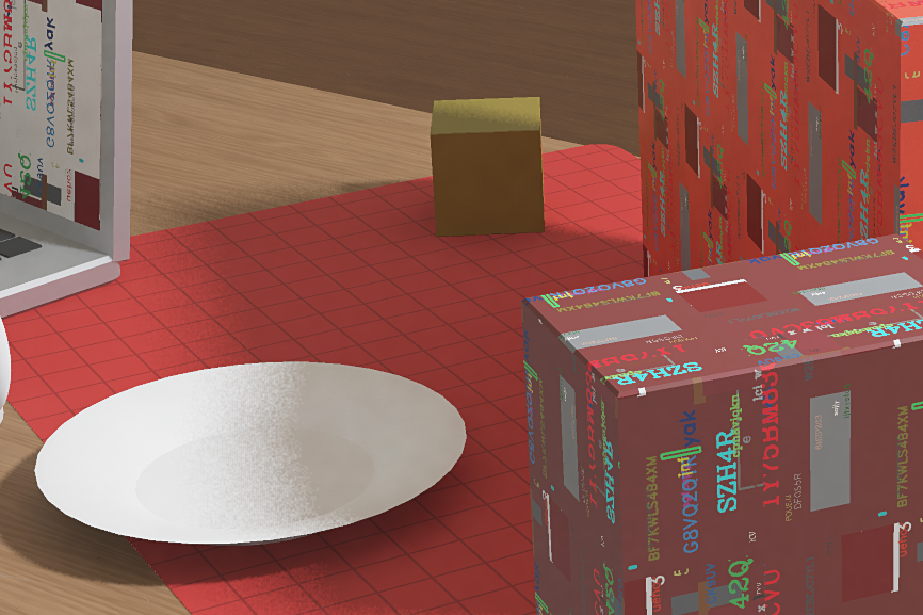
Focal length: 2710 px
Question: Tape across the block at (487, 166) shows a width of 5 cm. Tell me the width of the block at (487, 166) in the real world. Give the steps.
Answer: Physical size = 5.0 cm (given)
There's nothing to calculate: the width is 5.0 cm.
